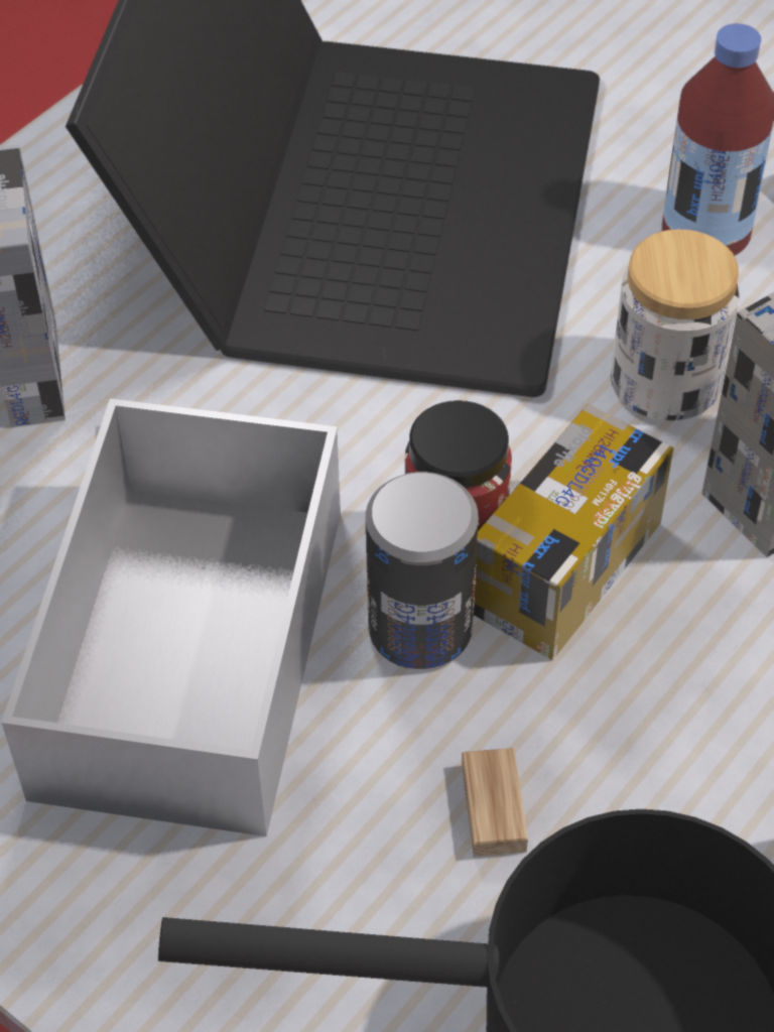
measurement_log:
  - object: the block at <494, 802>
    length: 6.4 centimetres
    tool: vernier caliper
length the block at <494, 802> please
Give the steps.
Real size = 6.4 cm (from the question)
There's nothing to calculate: the length is 6.4 cm.
